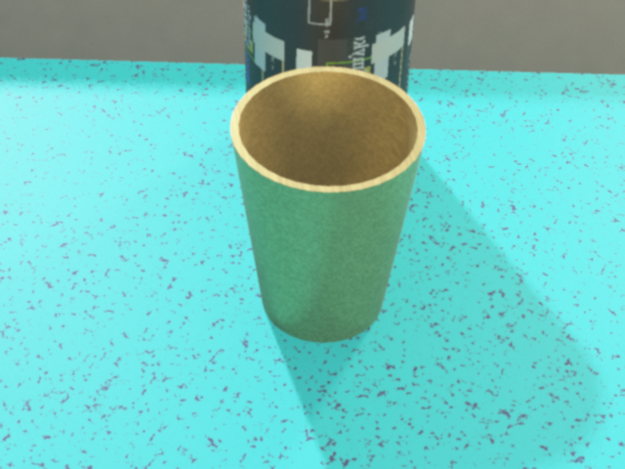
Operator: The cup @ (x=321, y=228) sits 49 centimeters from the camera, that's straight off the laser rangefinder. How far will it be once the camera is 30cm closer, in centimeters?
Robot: 19cm
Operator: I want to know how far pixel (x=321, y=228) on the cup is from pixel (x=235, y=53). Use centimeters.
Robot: about 37.3cm
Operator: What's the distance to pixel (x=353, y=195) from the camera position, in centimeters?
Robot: about 47.7cm
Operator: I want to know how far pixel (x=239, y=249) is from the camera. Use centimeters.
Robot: about 58.5cm
